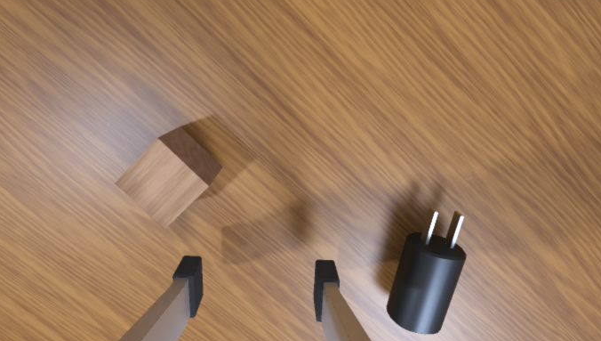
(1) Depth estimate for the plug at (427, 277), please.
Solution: Roughly 16.5 centimeters.
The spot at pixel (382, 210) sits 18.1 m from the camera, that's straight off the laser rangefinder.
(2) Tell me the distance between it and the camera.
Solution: Roughly 18.1 centimeters. The 18.1 m figure must have the wrong number or unit.
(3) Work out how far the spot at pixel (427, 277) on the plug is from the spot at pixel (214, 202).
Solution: They're about 11.5 centimeters apart.
